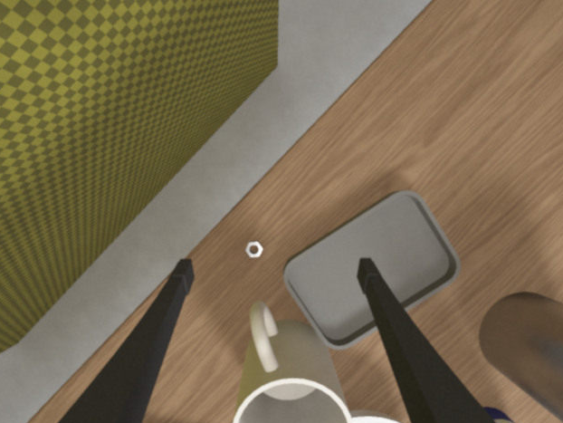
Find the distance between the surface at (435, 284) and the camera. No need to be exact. 25 centimeters
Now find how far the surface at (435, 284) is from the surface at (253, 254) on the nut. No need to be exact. 16 centimeters
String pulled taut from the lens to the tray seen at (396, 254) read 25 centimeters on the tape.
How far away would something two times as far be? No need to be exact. 50 centimeters
